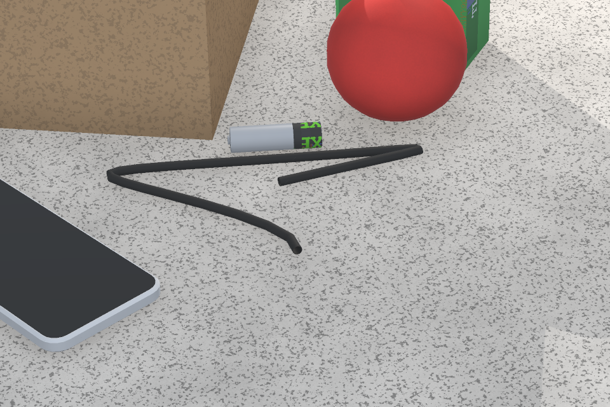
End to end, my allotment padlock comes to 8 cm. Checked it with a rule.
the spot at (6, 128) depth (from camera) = 110.8 cm.
